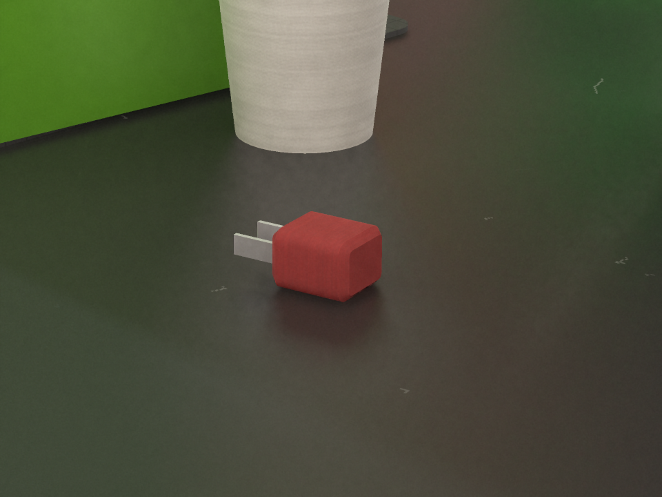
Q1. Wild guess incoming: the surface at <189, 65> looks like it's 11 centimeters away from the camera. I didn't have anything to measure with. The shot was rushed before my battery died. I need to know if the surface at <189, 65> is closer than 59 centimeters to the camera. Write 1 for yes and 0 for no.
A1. 0

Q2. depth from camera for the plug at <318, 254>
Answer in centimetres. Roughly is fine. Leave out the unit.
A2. 70

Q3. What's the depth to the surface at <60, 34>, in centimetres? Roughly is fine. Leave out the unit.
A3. 84

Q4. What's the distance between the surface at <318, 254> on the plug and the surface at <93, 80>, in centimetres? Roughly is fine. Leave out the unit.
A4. 18

